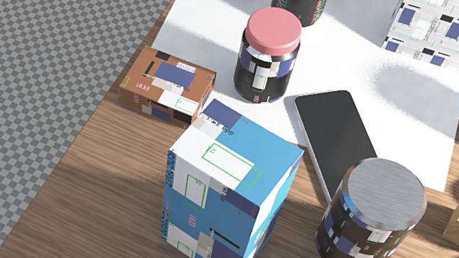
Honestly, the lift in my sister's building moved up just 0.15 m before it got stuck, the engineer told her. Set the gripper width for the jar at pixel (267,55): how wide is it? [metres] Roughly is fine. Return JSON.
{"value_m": 0.06}
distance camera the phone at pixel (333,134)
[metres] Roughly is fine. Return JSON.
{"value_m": 0.76}
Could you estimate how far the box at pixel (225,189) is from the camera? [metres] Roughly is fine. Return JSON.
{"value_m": 0.55}
